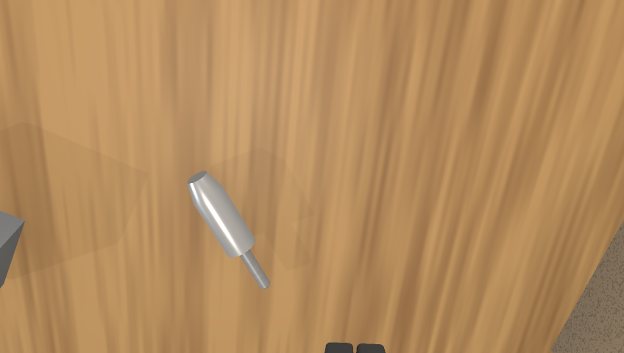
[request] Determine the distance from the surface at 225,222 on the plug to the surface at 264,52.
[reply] 5.4 cm
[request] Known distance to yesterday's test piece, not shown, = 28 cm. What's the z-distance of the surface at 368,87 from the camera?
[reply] 16.6 cm
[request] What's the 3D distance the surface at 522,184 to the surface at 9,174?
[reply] 16.7 cm
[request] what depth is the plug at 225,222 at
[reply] 17.3 cm
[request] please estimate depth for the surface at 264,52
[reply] 16.1 cm
